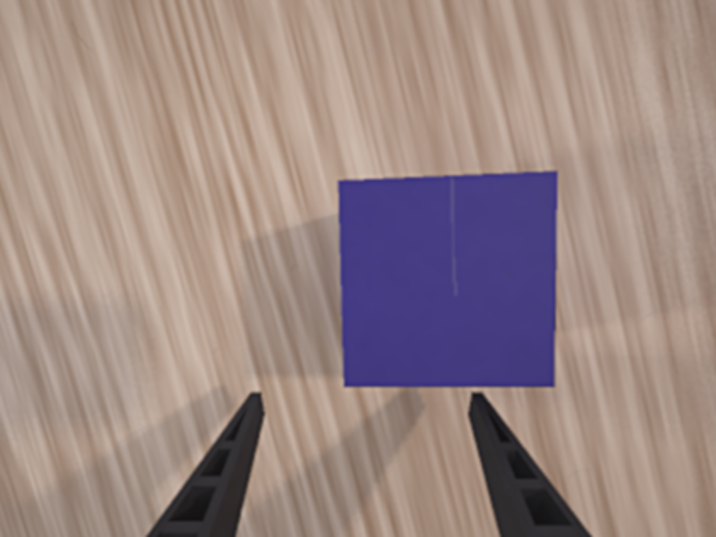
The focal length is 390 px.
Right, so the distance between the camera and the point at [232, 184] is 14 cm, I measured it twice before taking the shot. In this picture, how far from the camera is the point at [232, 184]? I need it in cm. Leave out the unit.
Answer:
14
